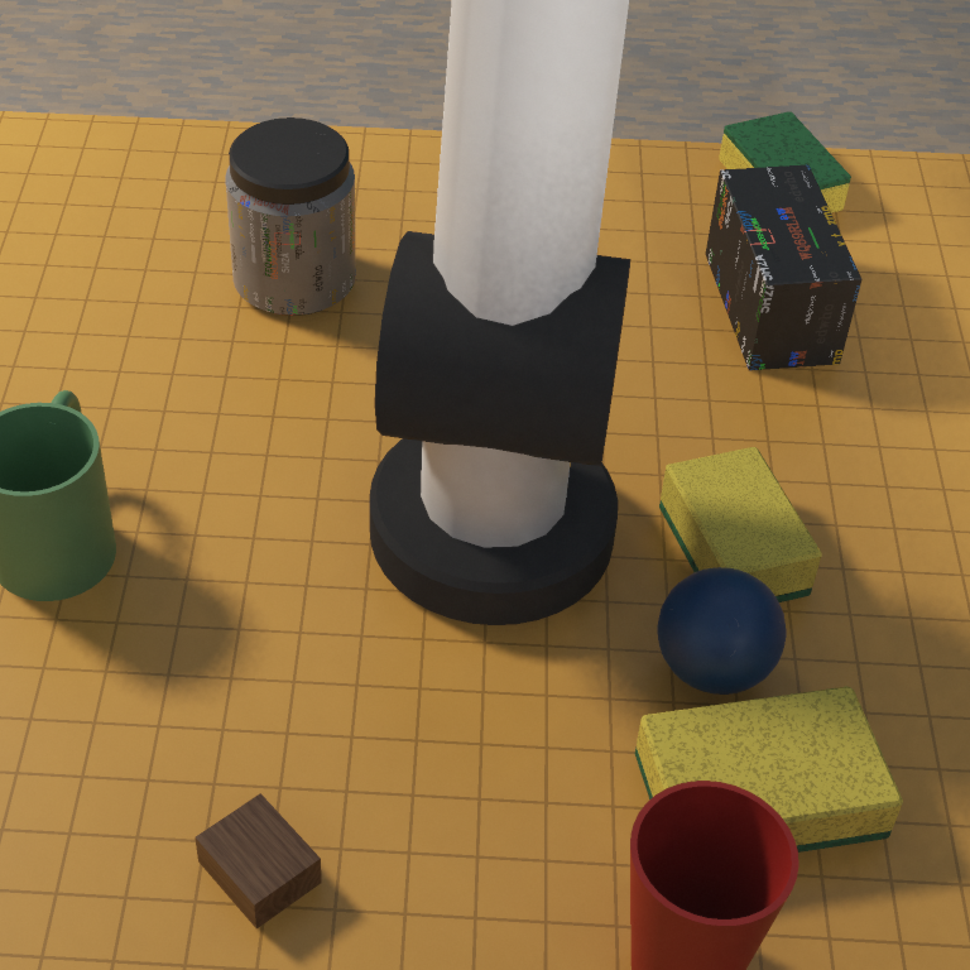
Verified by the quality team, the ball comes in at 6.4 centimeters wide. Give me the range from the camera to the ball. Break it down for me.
True size ≈ 6.4 cm (given)
Edge pixels: (670, 665), (773, 596)
Size in the image = √((773 − 670)² + (665 − 596)²) = 124 px
Focal length ≈ 1730 px
Depth = focal length × true size ÷ size in the image = 1730 × 6.4 ÷ 124 = 89.3 cm
